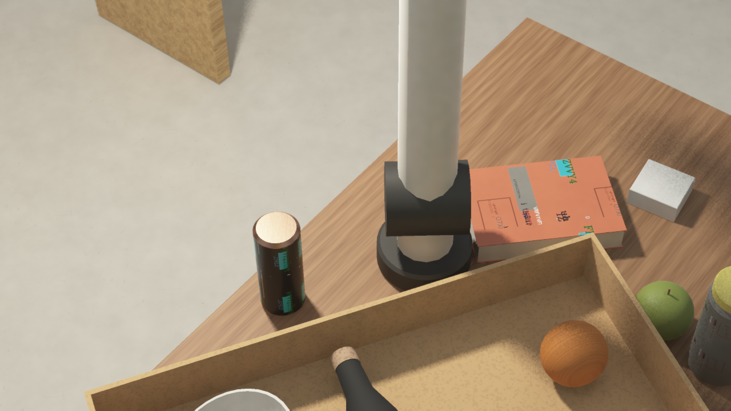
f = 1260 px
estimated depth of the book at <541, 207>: 154 cm.
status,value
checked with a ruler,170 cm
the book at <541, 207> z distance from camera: 170 cm.
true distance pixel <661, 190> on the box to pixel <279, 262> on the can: 55 cm.
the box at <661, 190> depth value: 173 cm.
